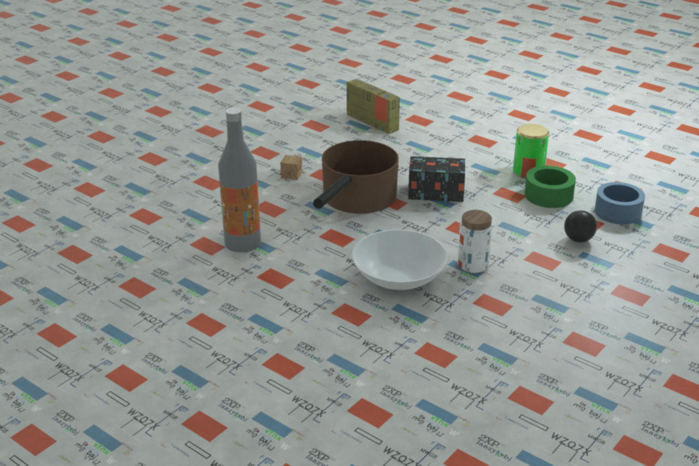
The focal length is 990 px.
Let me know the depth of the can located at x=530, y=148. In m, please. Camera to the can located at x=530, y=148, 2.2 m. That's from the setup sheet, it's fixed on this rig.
2.2 m
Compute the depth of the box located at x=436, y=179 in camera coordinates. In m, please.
2.13 m
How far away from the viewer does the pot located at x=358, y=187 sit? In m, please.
2.08 m
